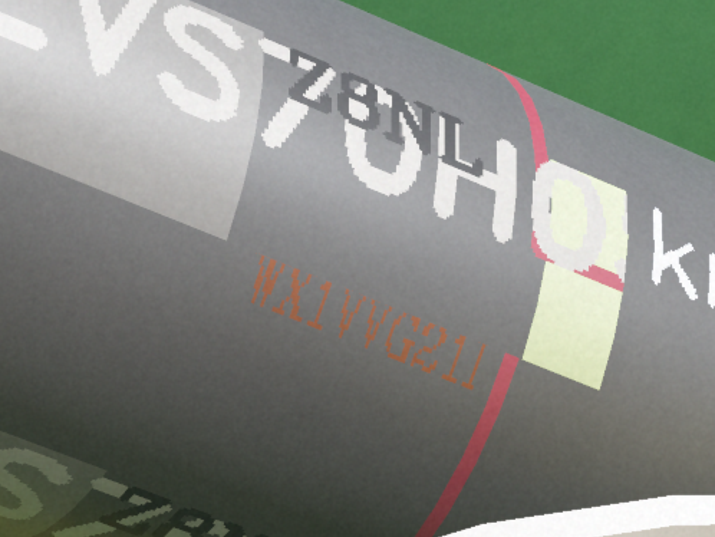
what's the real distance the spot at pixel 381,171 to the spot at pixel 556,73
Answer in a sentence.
A string stretched from the spot at pixel 381,171 to the spot at pixel 556,73 would measure 13 cm.
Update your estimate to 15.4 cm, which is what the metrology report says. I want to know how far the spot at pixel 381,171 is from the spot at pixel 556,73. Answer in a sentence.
Taking depth into account, the spot at pixel 381,171 and the spot at pixel 556,73 are 15.4 cm apart.
